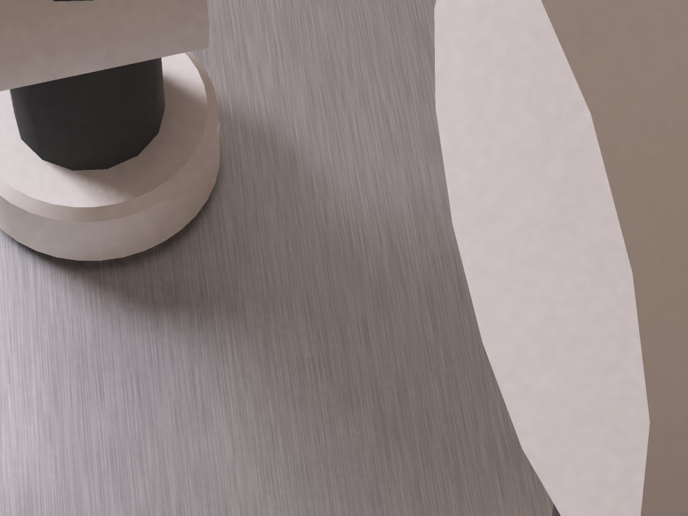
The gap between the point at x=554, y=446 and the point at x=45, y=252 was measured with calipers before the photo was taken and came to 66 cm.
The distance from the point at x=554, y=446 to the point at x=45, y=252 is 66 cm.
